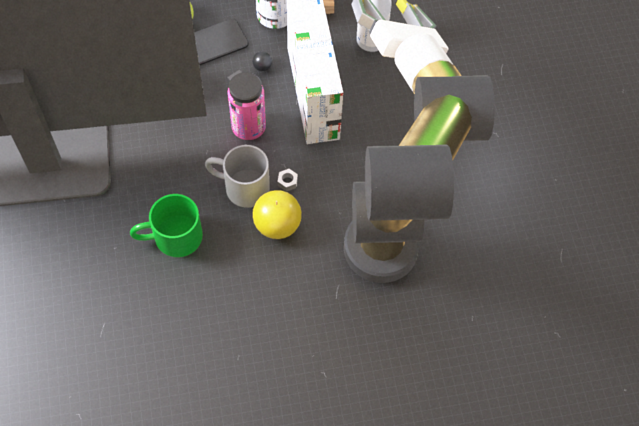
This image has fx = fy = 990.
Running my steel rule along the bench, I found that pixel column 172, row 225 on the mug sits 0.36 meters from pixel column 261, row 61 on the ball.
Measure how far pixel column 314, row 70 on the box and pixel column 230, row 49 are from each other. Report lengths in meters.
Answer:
0.26 meters
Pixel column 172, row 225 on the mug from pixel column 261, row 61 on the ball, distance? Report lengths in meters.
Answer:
I'll go with the given 0.36 meters.
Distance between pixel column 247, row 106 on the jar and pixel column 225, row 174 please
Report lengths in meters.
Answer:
0.12 meters
